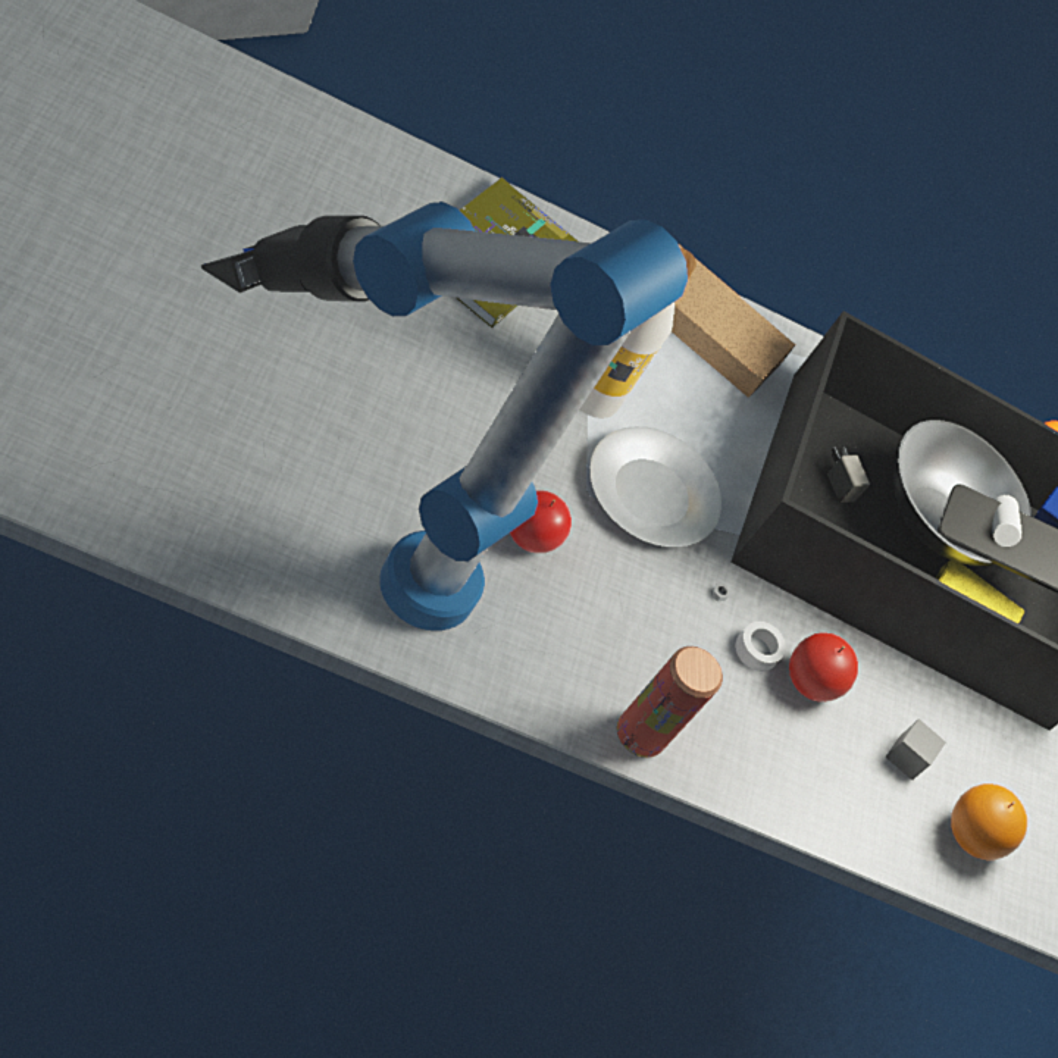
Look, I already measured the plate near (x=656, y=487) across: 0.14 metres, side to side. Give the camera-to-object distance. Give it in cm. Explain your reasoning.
Actual size ≈ 14.0 cm (from the question)
Edge pixels: (592, 455), (718, 518)
Apparent size = √((718 − 592)² + (518 − 455)²) = 141 px
Focal length ≈ 1860 px
Depth = focal length × actual size ÷ apparent size = 1860 × 14.0 ÷ 141 = 184.7 cm
